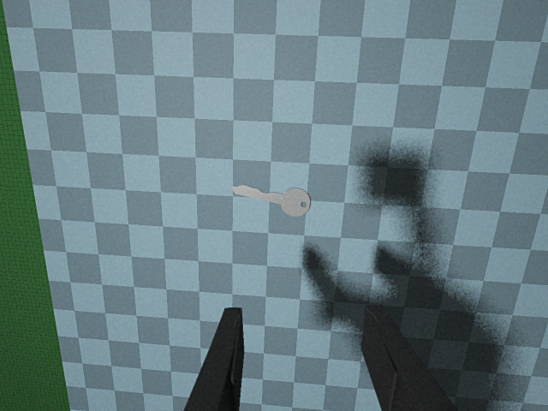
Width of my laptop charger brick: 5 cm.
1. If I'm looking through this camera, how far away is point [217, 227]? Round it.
23 cm.
